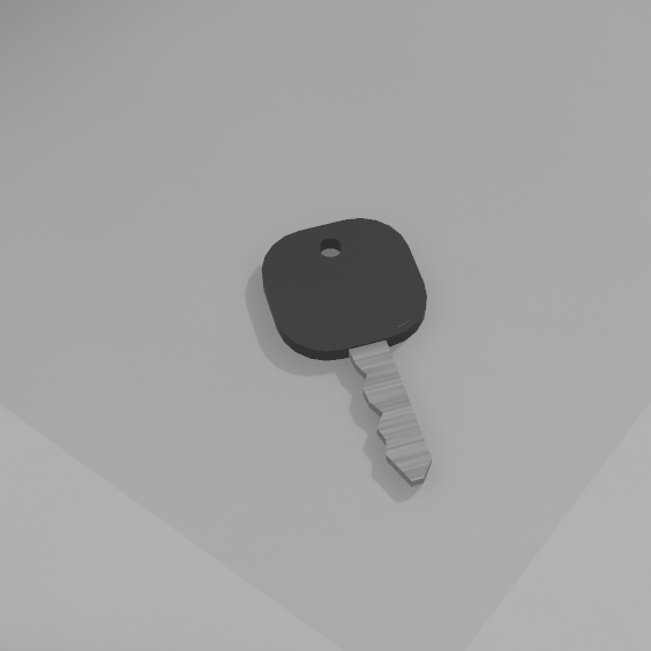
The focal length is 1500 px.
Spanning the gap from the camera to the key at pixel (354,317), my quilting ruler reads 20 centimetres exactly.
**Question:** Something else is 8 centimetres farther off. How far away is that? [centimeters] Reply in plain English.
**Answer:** That comes to 28 centimetres.

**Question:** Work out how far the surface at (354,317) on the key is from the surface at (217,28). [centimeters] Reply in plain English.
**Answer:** The vector from the surface at (354,317) on the key to the surface at (217,28) has a length of 6.1 centimetres.

